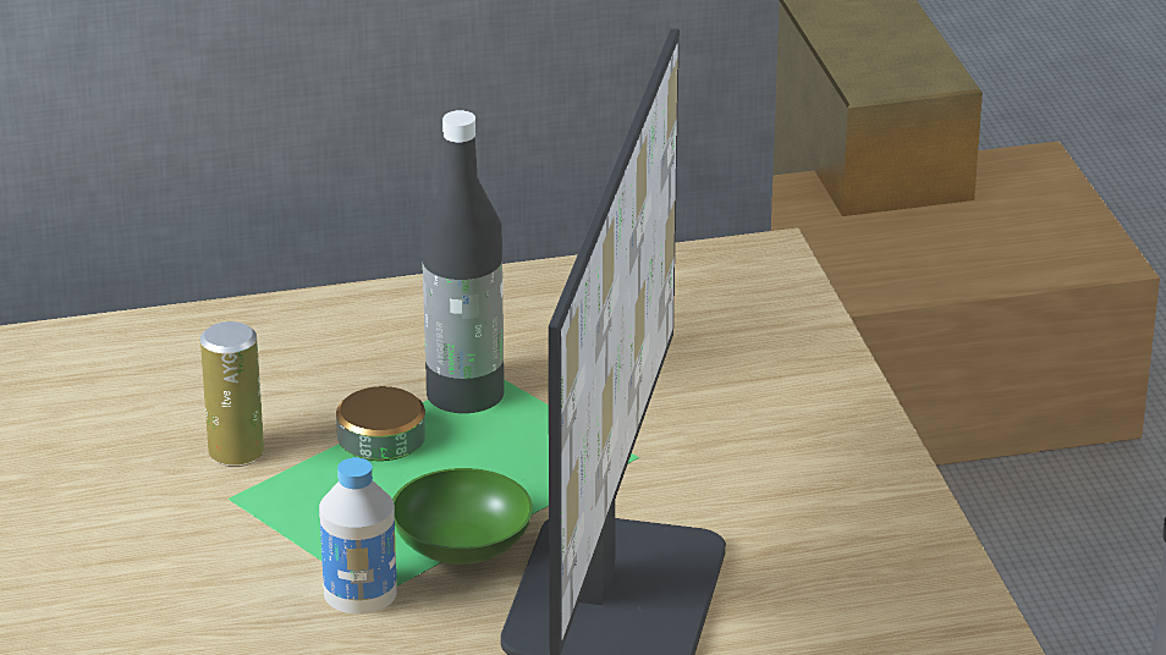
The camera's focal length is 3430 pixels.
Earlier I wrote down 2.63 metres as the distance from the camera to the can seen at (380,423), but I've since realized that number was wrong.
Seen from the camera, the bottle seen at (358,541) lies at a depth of 3.01 metres.
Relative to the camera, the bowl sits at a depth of 3.17 metres.
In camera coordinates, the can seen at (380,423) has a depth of 3.24 metres.
